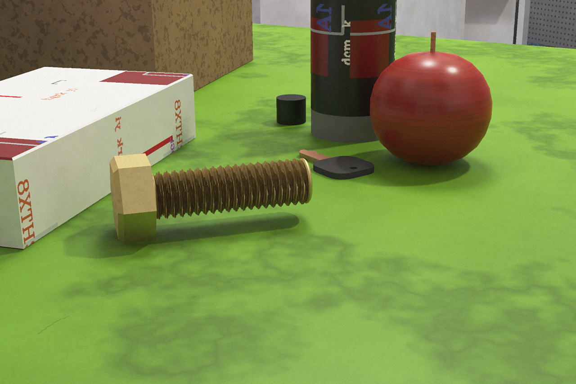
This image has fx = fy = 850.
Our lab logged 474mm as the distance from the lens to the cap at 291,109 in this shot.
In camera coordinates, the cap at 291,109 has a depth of 474mm.
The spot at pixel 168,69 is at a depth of 521mm.
